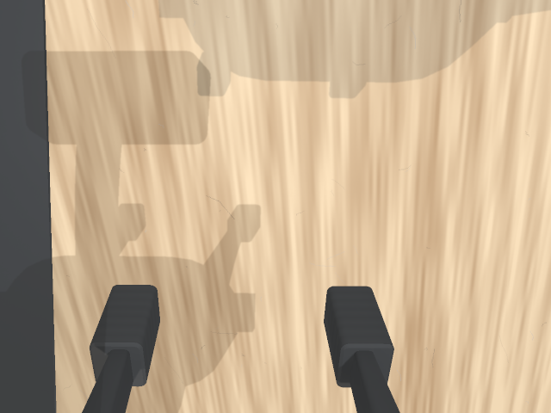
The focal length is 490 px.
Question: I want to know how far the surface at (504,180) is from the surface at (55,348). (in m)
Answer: Straight line: 0.225 m.

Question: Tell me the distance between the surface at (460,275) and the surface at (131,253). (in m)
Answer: Estimated: 0.151 m.

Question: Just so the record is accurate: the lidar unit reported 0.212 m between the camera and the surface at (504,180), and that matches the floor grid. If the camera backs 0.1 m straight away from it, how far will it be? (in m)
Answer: That would be 0.312 m.

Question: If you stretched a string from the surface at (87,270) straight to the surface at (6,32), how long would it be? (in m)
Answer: It comes to 0.106 m.

